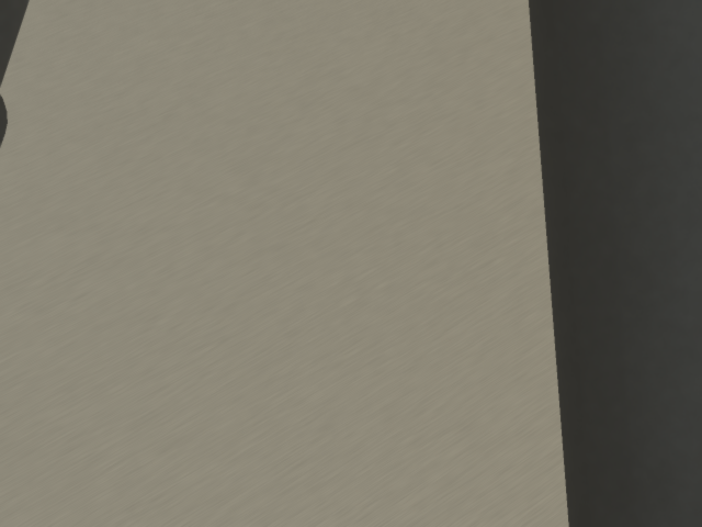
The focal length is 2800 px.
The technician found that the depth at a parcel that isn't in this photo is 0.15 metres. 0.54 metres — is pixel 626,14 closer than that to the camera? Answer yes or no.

No

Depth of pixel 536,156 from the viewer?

Approximately 1.77 metres

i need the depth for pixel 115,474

Approximately 1.391 metres

